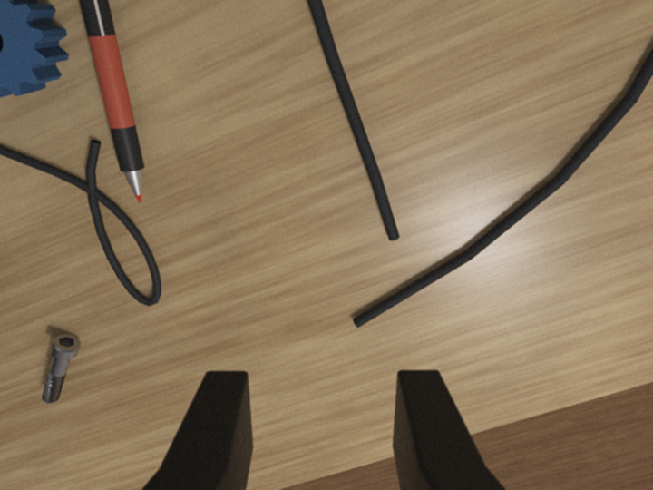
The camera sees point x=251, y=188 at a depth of 25.4 cm.
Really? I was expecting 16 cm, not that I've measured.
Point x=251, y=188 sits 25.4 cm from the camera.
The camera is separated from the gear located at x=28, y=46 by 20.6 cm.
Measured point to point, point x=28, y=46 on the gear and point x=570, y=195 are 26.4 cm apart.
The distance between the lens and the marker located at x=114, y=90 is 22.2 cm.
